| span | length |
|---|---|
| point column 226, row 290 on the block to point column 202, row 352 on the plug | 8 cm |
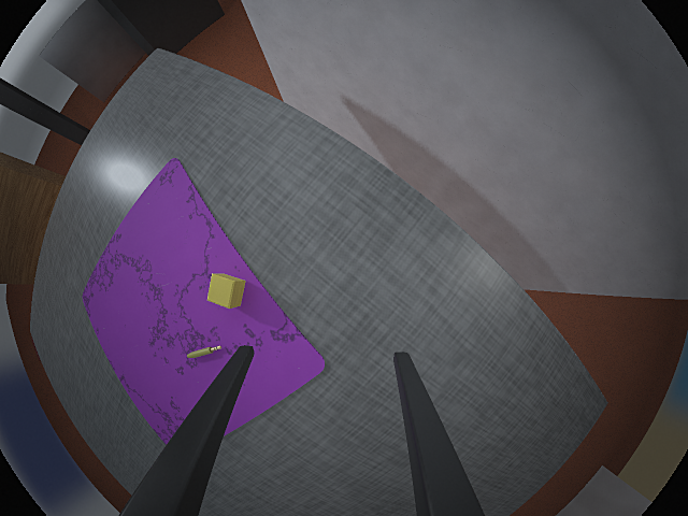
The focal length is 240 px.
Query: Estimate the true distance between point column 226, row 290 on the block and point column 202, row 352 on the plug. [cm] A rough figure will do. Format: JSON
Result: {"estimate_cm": 8}
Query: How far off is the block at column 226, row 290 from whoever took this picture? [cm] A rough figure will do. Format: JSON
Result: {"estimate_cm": 19}
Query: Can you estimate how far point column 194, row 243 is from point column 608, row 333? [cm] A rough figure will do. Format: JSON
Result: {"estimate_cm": 194}
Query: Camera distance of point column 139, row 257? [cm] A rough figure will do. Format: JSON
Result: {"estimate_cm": 22}
